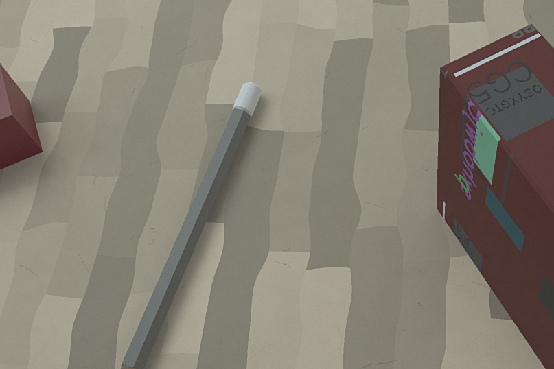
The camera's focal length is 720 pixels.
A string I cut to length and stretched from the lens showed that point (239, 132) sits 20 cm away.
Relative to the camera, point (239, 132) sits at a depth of 20 cm.
